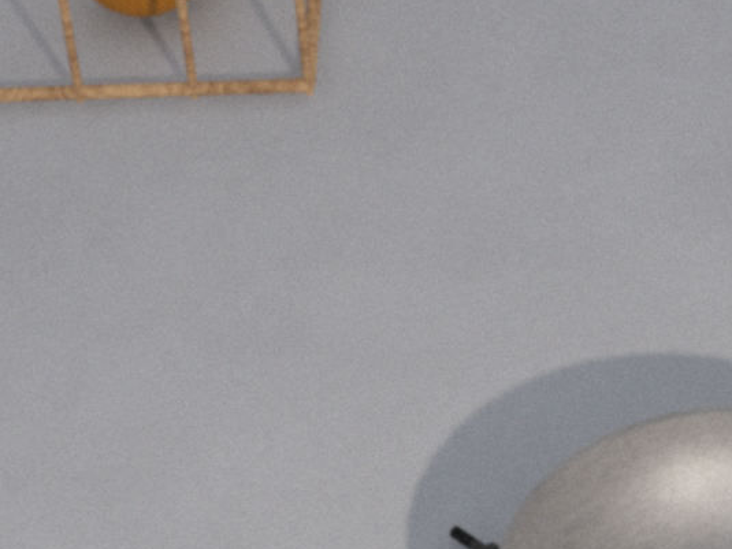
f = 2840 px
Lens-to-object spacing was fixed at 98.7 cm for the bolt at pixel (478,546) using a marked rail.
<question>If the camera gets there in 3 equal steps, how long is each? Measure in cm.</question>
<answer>32.9</answer>
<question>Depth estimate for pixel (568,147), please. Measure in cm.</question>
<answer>115.7</answer>
